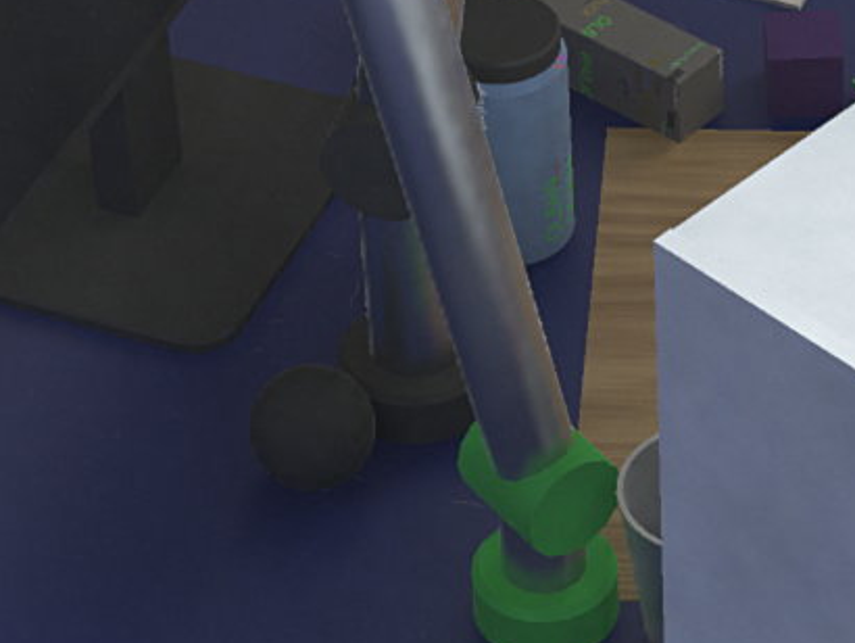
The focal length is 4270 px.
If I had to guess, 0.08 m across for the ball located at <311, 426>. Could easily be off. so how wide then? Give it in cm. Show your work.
Distance from the camera ≈ 219.0 cm
Opposite edges: (249, 426), (374, 426)
Size in the image = 374 − 249 = 125 px
Real size = distance from the camera × size in the image / focal length = 219.0 × 125 / 4270 = 6.4 cm
